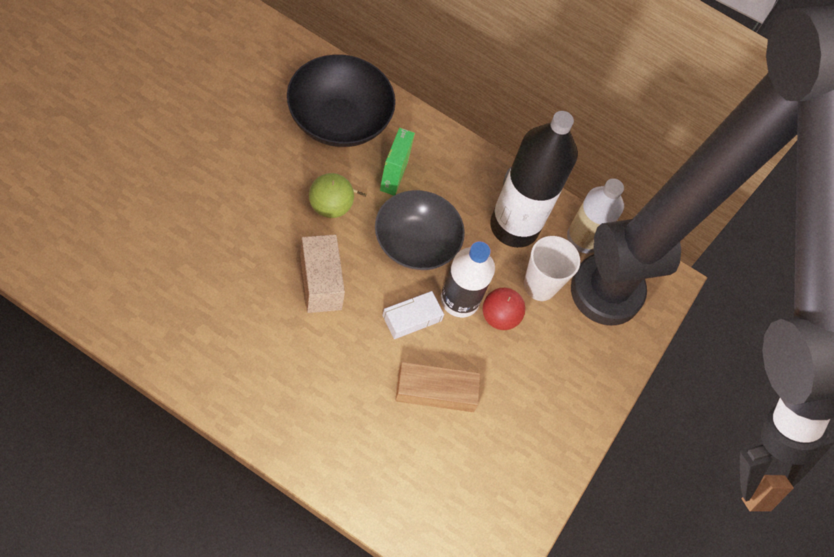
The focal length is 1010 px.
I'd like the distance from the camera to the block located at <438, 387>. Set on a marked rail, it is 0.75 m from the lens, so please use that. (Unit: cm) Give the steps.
Depth: about 75.0 cm (your figure)
There's nothing to calculate: the depth is 75.0 cm.
